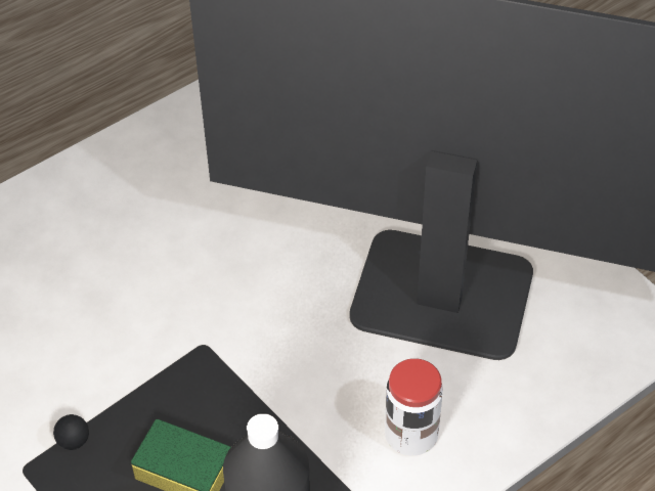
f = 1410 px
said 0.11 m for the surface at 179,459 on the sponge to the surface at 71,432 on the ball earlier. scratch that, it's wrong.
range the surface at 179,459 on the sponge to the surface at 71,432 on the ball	0.14 m
